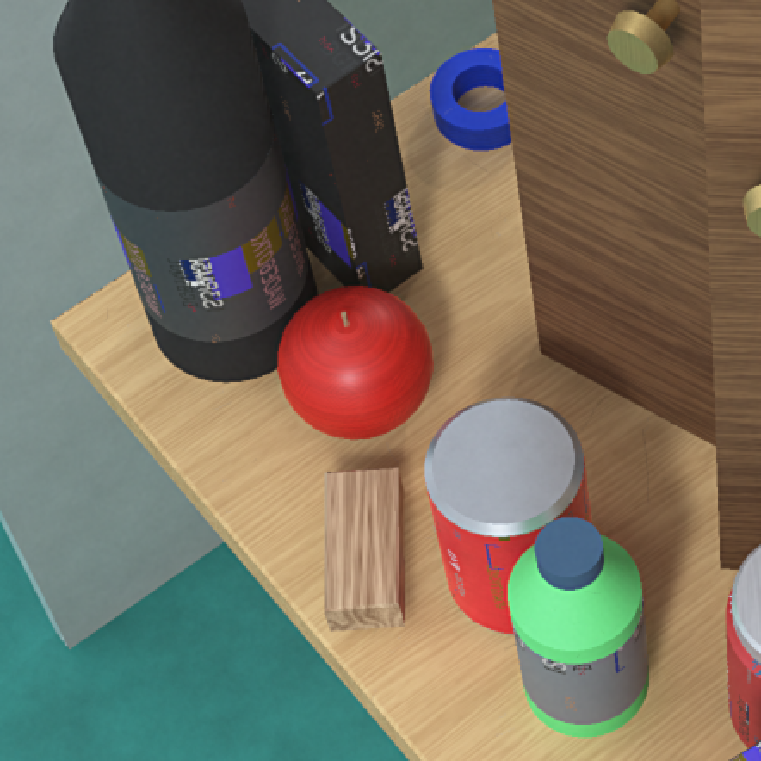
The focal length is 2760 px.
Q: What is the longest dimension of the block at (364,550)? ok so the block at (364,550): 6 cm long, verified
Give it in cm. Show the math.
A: Real span = 6.0 cm (from the question)
There's nothing to calculate: the length is 6.0 cm.
